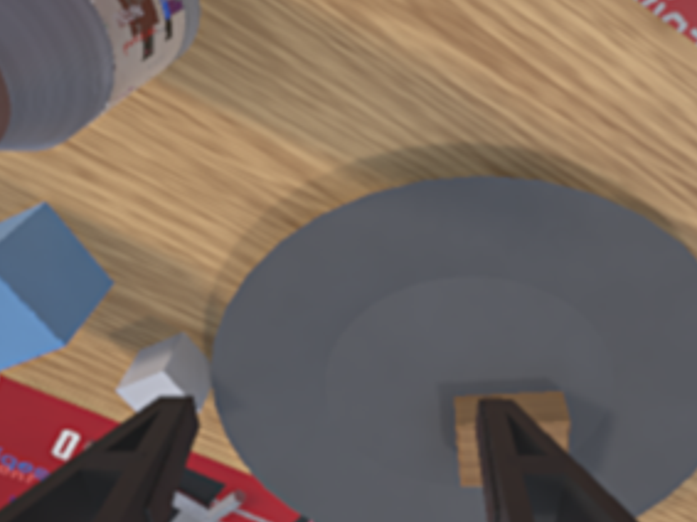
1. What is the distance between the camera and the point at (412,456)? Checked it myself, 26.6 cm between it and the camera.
26.6 cm.
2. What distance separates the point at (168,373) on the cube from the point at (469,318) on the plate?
About 11.2 cm.
